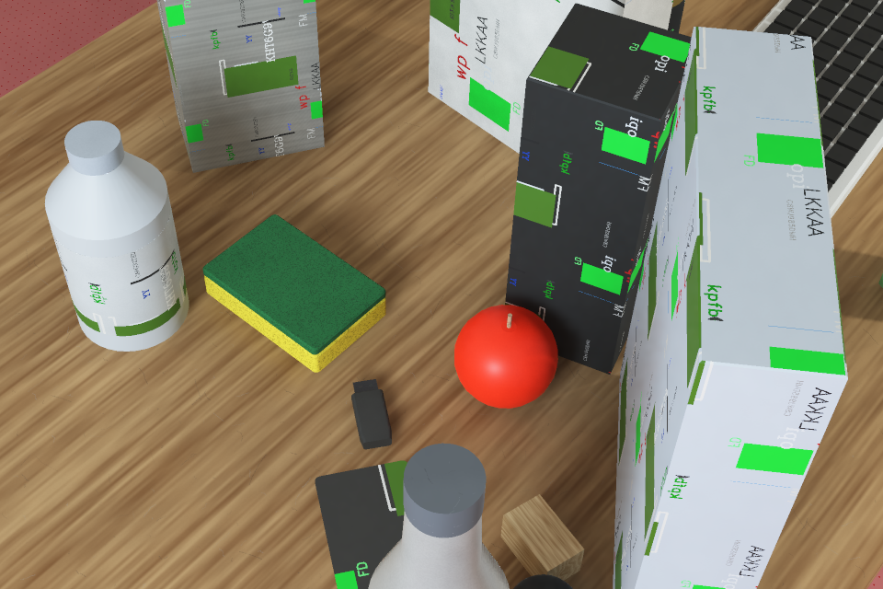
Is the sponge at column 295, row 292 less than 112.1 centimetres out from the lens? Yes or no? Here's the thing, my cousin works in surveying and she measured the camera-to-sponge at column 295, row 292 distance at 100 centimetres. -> yes
